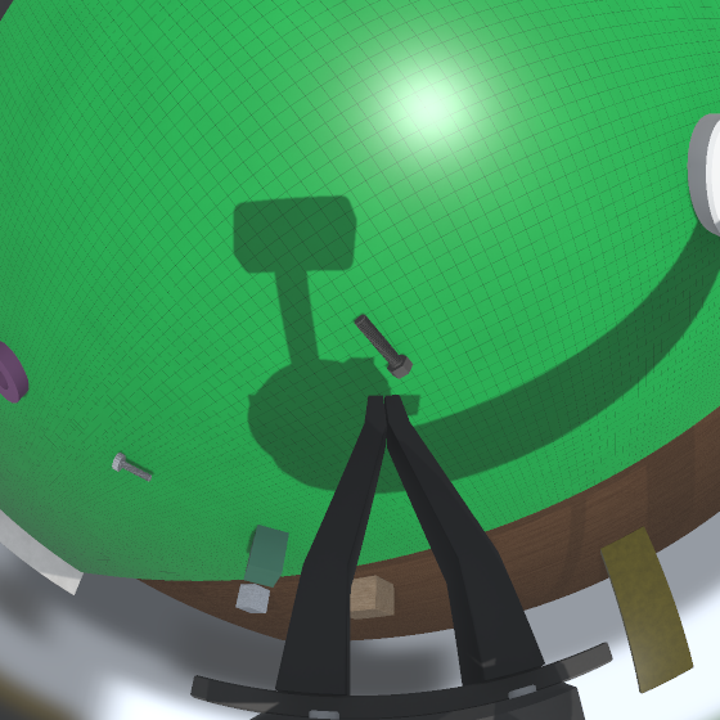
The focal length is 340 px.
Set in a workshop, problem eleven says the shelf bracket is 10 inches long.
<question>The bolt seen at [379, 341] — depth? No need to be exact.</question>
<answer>about 7 inches</answer>
